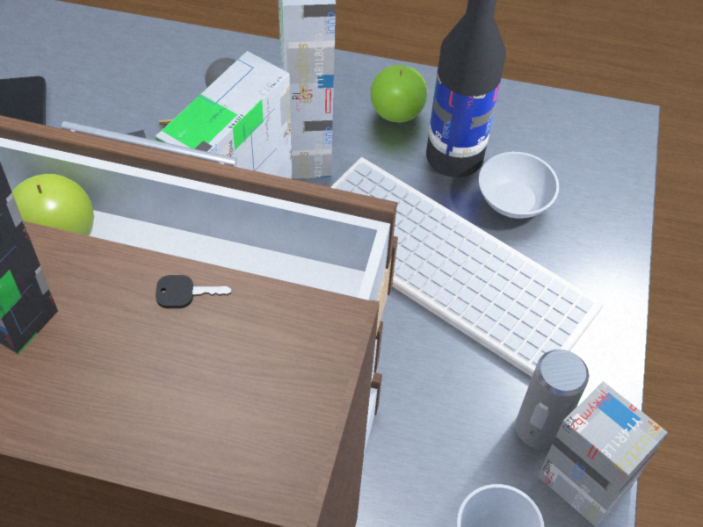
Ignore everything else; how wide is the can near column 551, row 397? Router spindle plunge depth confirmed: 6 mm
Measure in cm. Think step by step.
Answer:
Distance ≈ 103.8 cm
Endpoints: (528, 387), (572, 409)
Size in the image = √((572 − 528)² + (409 − 387)²) = 49 px
Focal length ≈ 1030 px
True size = distance × size in the image ÷ focal length = 103.8 × 49 ÷ 1030 = 4.9 cm
